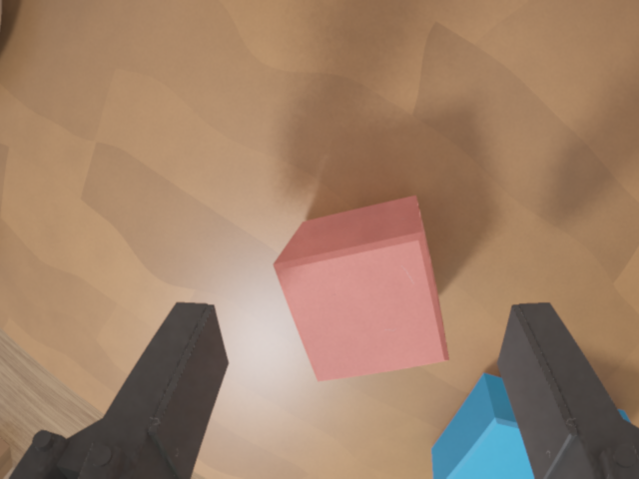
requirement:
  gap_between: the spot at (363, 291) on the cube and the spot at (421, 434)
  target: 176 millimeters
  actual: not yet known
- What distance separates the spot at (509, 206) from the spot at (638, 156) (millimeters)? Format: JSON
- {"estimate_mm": 54}
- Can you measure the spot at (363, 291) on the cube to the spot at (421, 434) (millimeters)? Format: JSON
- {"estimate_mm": 107}
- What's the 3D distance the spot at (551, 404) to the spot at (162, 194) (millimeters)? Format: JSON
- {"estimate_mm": 146}
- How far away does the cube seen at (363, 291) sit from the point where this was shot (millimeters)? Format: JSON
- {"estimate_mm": 108}
